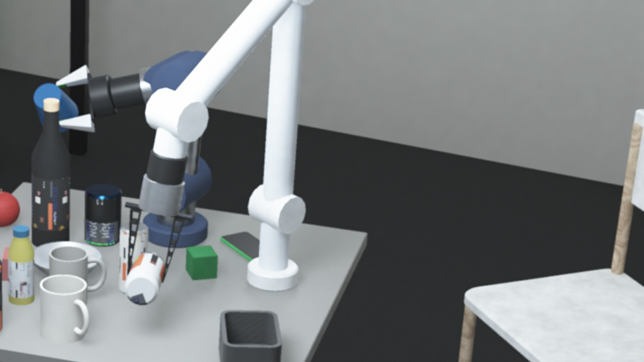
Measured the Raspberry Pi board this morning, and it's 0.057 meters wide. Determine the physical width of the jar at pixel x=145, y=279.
0.06 meters
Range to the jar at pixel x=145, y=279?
3.14 meters
